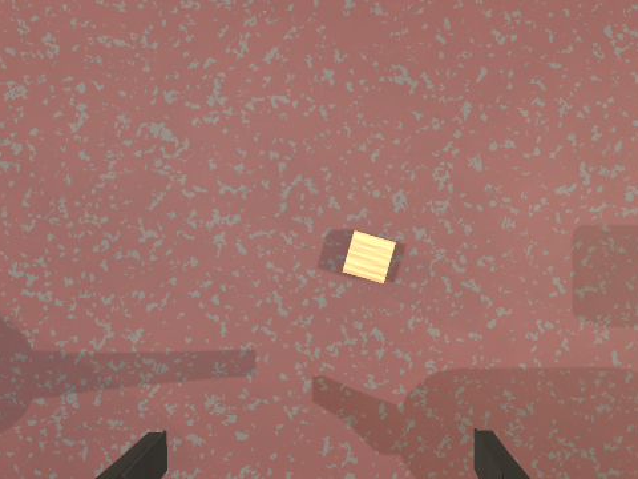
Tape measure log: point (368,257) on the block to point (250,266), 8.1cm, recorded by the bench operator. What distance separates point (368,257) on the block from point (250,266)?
8.1cm.
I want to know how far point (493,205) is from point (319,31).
15.9cm.
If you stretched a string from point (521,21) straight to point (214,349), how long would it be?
29.1cm.
